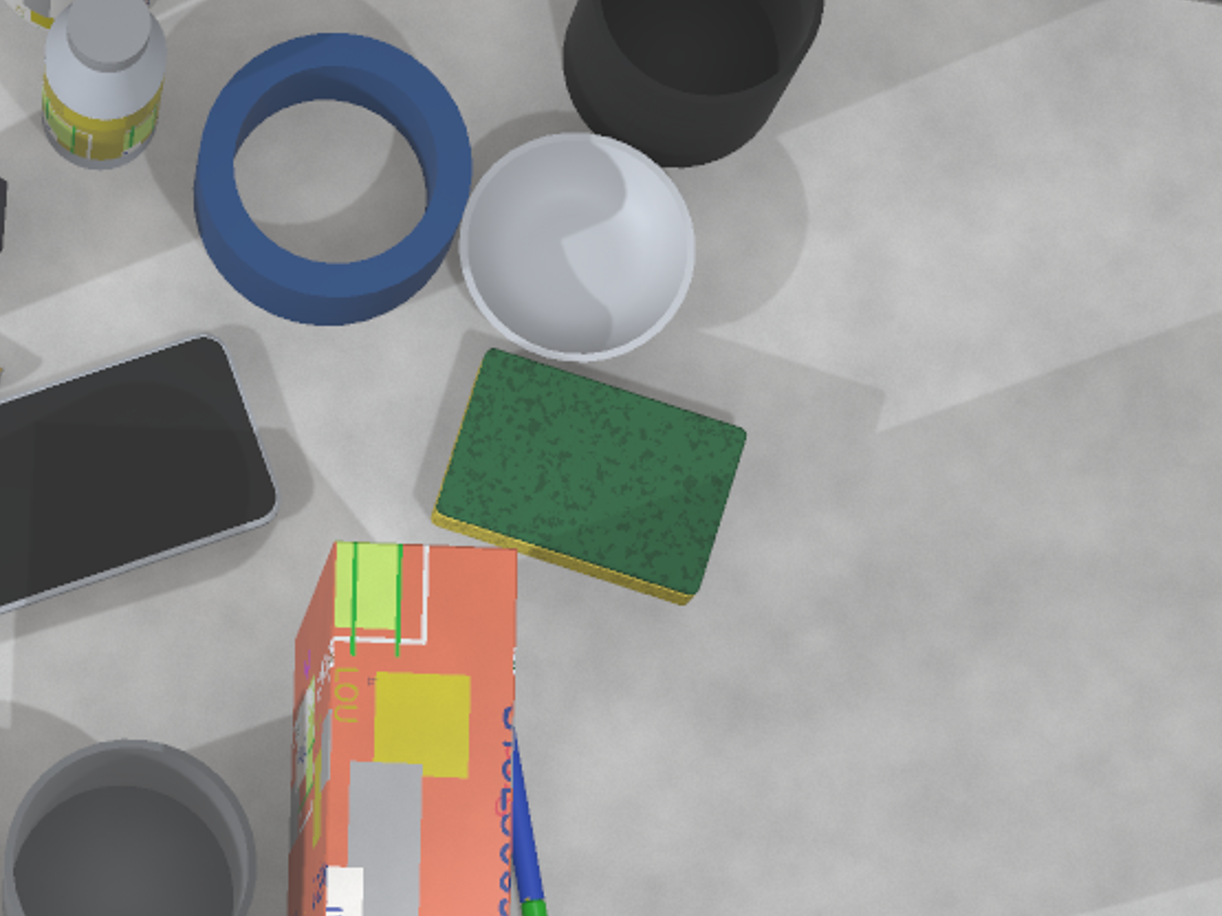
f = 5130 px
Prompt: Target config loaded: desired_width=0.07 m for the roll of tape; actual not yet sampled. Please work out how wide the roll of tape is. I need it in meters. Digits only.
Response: 0.1

